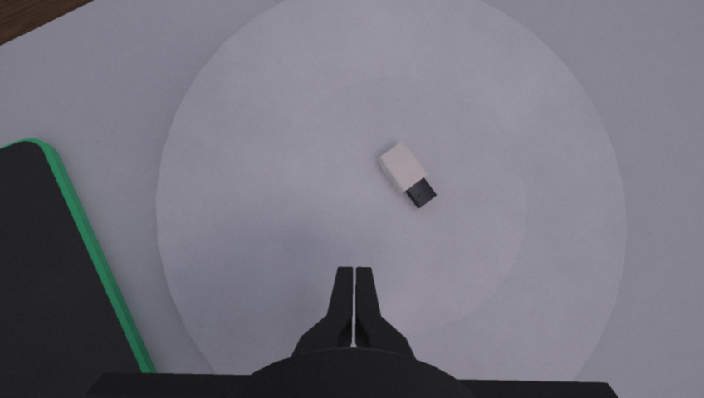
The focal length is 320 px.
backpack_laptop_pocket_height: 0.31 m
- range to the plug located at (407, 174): 0.168 m
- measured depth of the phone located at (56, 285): 0.143 m
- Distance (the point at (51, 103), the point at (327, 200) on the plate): 0.149 m
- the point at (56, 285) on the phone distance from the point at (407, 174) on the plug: 0.173 m
